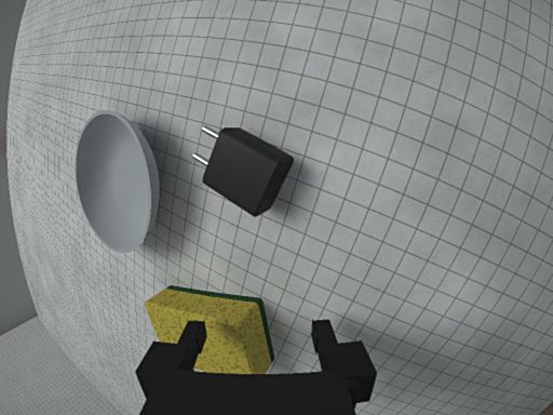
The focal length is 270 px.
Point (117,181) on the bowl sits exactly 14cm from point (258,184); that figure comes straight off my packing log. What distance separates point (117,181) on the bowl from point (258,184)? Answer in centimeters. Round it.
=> 14
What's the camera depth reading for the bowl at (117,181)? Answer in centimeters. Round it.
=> 20
